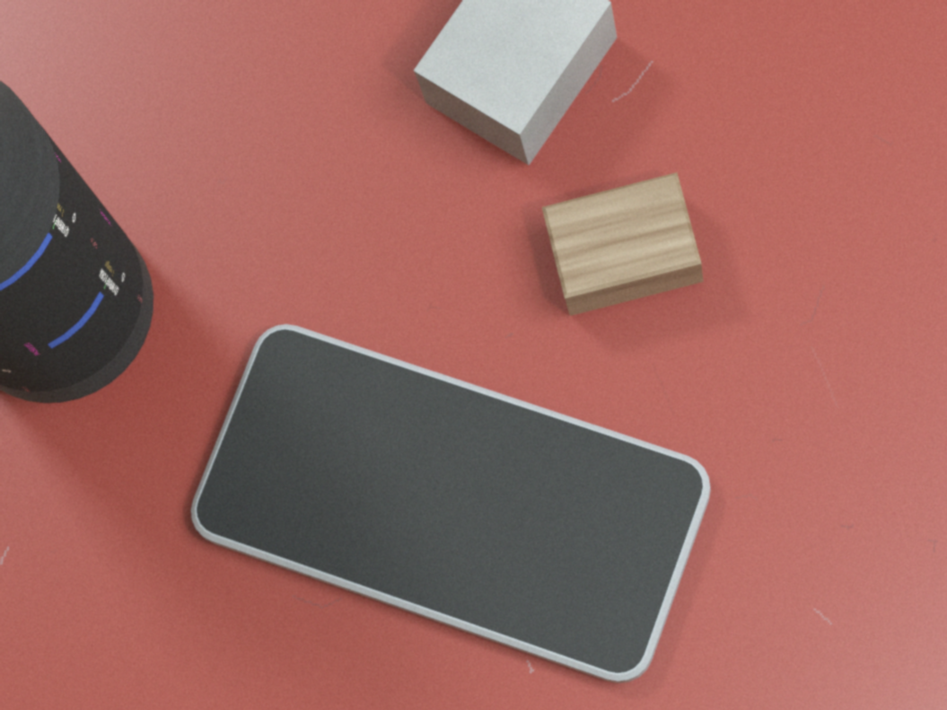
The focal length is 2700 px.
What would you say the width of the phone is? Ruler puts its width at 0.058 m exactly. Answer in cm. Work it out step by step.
Real size ≈ 5.8 cm (your figure)
No estimate is needed, so the answer is 5.8 cm.
